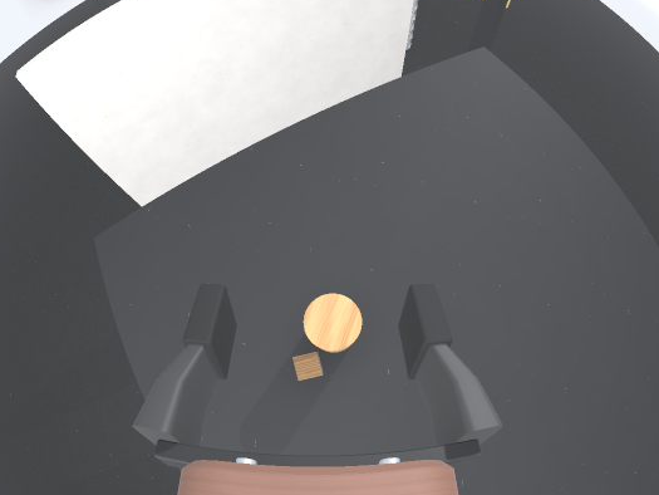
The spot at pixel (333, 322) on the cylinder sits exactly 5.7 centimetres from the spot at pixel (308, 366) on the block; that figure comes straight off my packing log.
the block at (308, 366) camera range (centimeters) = 23.5
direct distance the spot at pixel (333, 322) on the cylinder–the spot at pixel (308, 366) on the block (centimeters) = 5.7
